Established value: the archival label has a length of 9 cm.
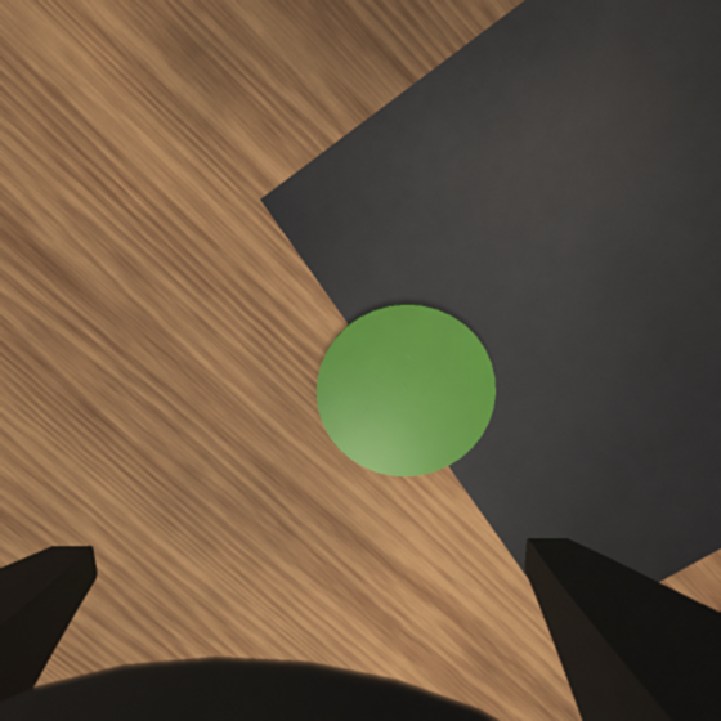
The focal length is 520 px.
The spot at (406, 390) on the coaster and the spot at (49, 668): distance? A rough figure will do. Roughly 27 cm in a straight line.
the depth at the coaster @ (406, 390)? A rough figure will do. The depth is 26 cm.
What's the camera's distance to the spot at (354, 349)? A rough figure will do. Depth: 26 cm.
